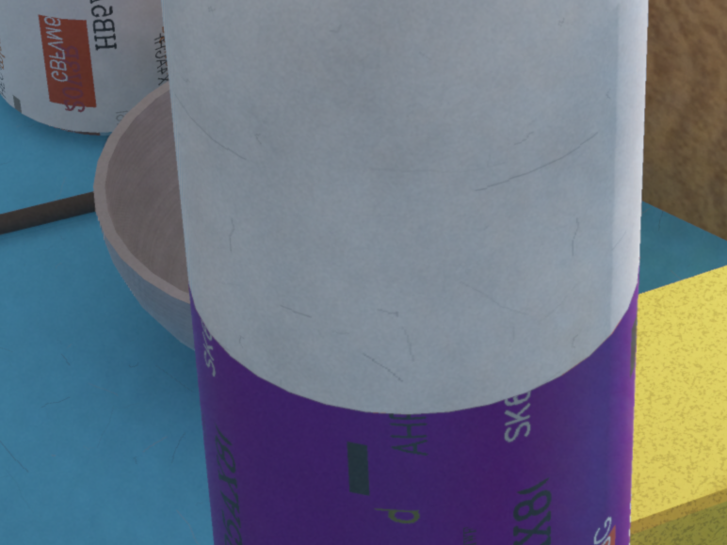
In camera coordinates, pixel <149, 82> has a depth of 84.6 centimeters.
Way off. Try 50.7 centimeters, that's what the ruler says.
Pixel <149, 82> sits 50.7 centimeters from the camera.
